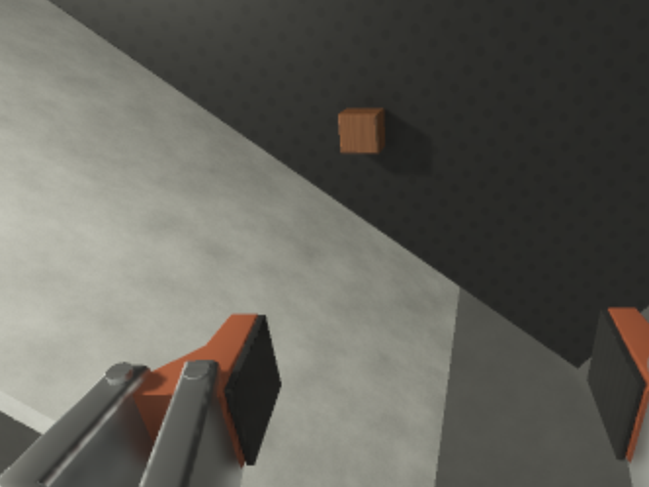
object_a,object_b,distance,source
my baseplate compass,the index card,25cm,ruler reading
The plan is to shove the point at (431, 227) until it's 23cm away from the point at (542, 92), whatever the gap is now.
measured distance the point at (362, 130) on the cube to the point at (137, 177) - 43cm.
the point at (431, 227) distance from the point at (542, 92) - 12cm.
